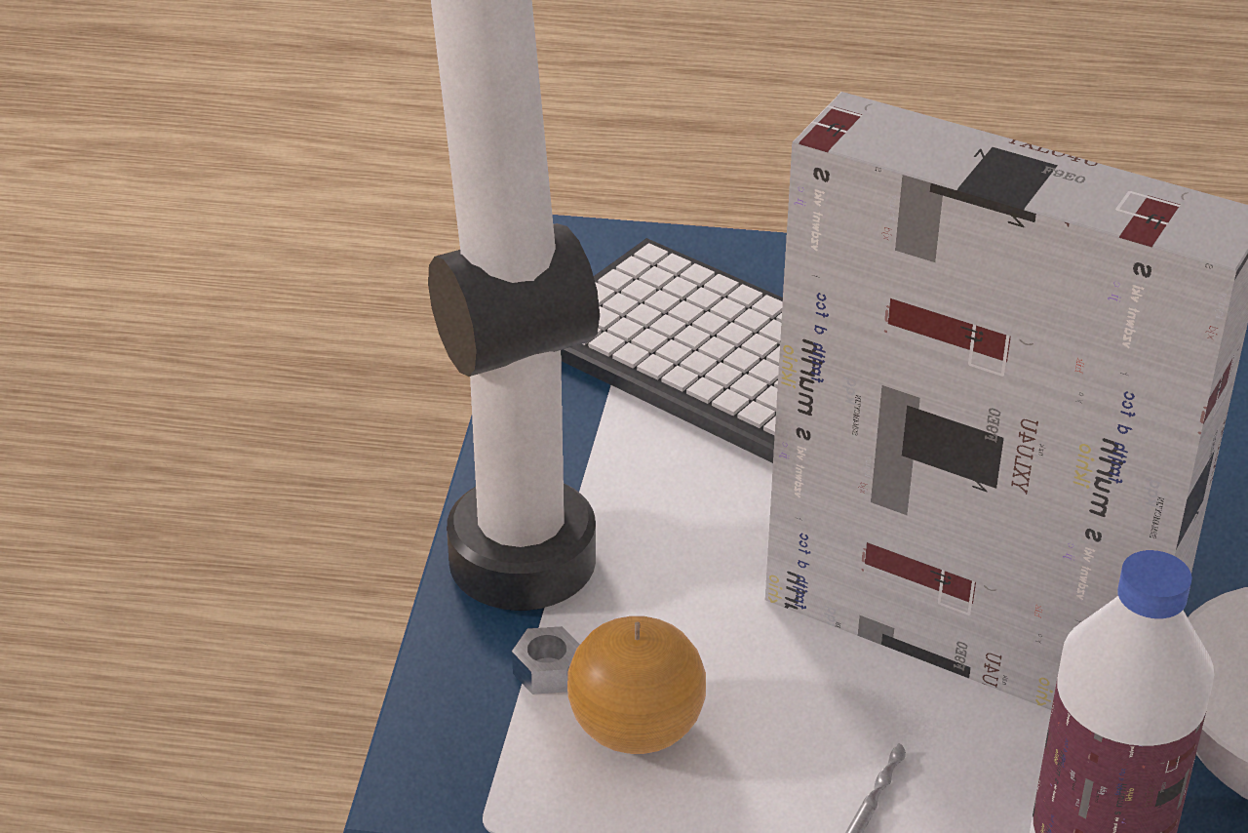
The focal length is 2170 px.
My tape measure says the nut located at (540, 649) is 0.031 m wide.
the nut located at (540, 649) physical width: 0.031 m
